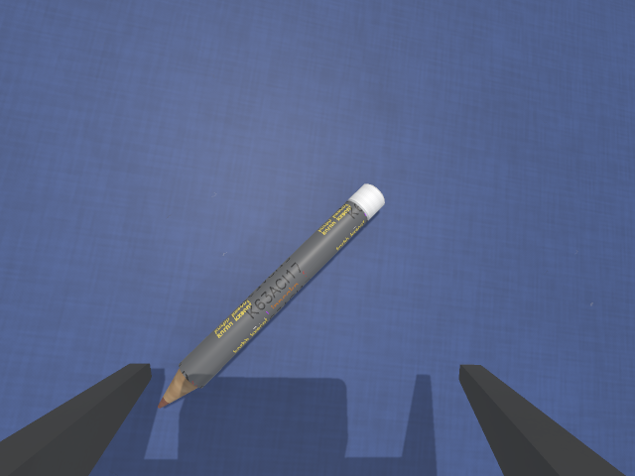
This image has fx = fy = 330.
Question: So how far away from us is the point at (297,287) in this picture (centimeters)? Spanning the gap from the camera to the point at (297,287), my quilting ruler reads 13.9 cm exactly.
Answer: 13.9

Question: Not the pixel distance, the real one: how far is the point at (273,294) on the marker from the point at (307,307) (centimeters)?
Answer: 2.1

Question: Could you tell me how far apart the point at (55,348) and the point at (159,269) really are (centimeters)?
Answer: 4.9

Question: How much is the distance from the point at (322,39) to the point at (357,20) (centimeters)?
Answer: 2.3

